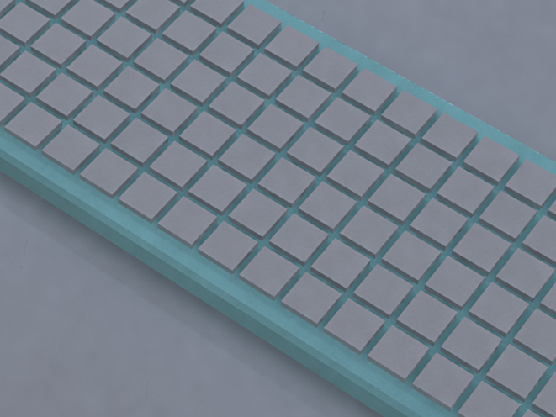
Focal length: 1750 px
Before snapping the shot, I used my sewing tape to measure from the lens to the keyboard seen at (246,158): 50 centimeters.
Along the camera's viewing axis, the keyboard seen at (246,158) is 50 centimeters out.
